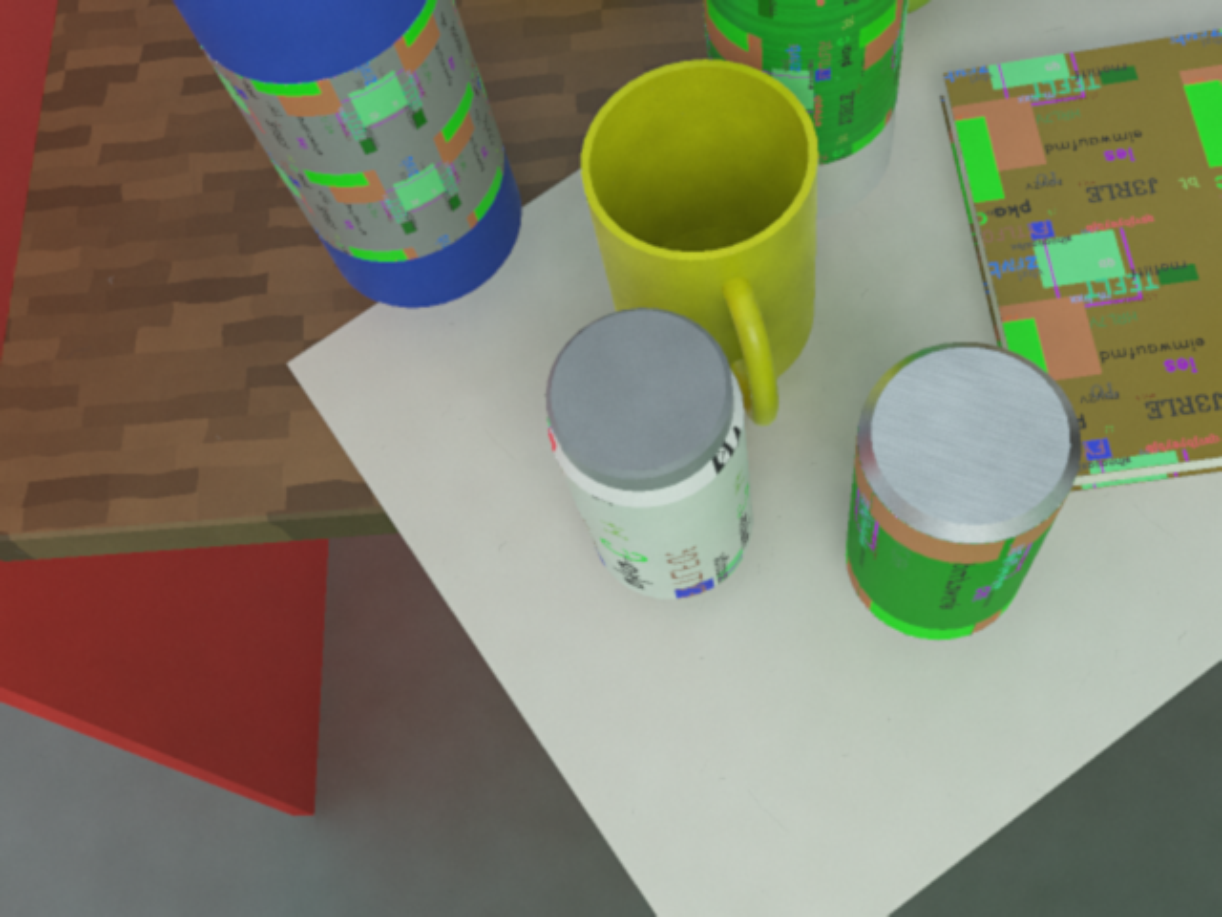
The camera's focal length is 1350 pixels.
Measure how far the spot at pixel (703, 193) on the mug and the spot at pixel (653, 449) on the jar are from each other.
About 183 mm.
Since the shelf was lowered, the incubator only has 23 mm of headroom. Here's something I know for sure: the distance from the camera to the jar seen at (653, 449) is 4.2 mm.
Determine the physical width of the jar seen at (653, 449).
About 60 mm.
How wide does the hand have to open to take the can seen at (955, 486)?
About 63 mm.
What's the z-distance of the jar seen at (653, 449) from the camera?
Roughly 410 mm. The 4.2 mm figure must have the wrong number or unit.
